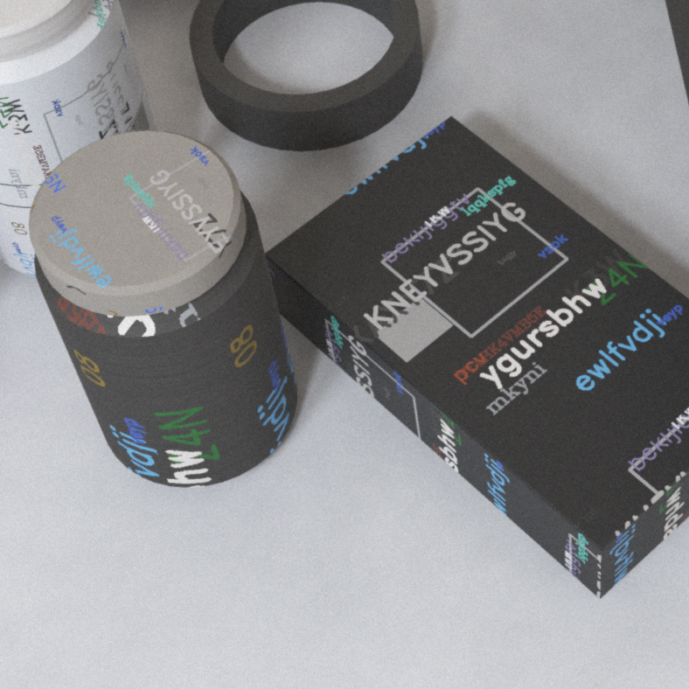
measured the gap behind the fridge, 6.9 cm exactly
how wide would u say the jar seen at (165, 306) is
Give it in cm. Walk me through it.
Distance ≈ 56.2 cm
Edge pixels: (68, 351), (267, 265)
Span in pixels = sqrt((267 - 68)^2 + (351 - 265)^2) = 217 px
Focal length ≈ 1740 px
Real span = distance * span in pixels / focal length = 56.2 * 217 / 1740 = 7.0 cm
